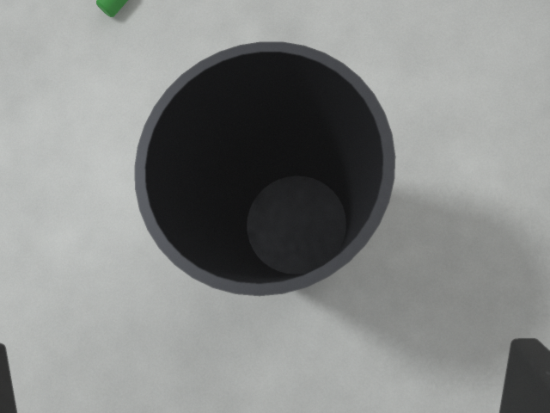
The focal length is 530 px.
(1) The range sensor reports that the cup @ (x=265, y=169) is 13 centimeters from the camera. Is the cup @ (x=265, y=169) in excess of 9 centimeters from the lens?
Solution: Yes
